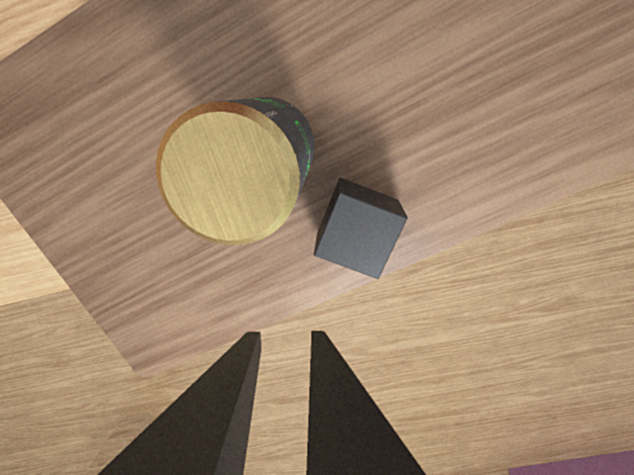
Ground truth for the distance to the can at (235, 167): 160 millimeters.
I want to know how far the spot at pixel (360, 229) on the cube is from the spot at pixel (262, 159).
It comes to 93 millimeters.
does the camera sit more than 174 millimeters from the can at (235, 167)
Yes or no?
no
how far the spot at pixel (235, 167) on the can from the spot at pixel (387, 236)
It comes to 109 millimeters.
